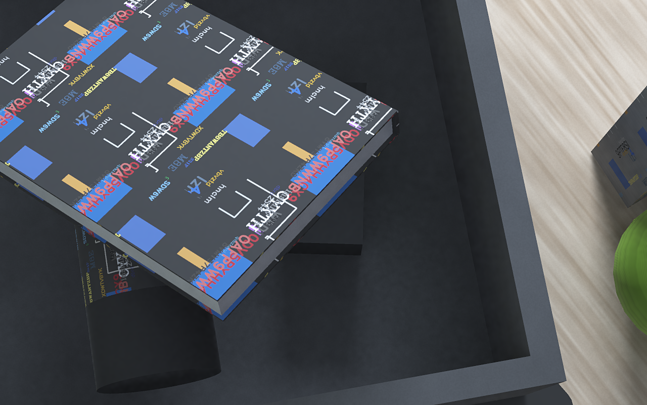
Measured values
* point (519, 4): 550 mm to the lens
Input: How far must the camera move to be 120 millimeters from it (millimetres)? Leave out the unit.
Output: 430
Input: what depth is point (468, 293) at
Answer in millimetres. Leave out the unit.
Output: 522
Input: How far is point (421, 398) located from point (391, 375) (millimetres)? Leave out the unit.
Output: 90
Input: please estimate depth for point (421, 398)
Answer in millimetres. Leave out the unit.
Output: 426
